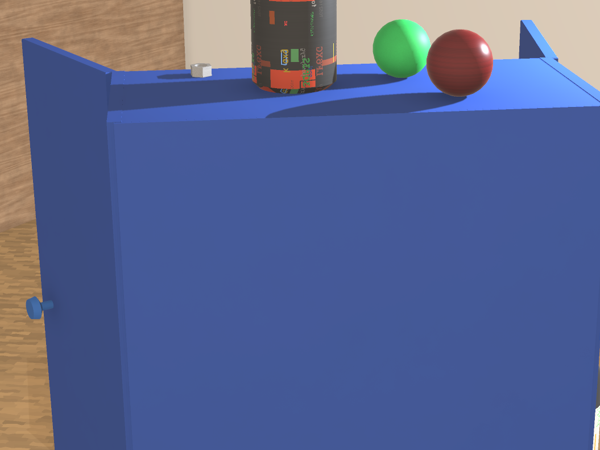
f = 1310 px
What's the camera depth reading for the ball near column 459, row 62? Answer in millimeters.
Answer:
1172 millimetres
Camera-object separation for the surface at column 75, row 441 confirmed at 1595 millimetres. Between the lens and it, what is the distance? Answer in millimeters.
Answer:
1595 millimetres
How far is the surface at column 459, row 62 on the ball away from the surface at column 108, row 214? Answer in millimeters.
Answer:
424 millimetres
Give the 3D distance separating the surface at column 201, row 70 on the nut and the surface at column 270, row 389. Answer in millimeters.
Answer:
321 millimetres
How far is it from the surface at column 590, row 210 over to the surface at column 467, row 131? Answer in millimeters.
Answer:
143 millimetres
